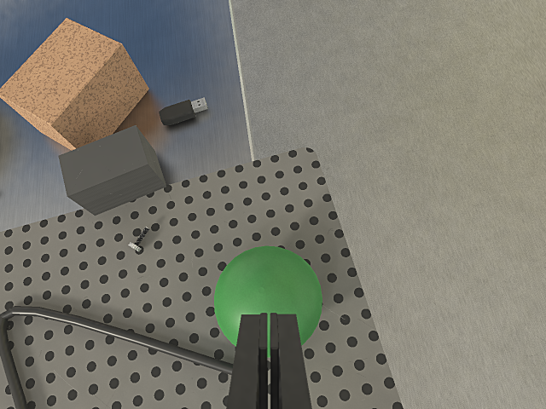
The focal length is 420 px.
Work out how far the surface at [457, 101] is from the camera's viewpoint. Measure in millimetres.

1247

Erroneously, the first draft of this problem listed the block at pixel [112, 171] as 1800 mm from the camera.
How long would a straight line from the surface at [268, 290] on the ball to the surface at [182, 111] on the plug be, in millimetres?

188

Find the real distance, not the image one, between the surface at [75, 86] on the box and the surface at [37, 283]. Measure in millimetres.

150

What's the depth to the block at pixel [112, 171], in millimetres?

299

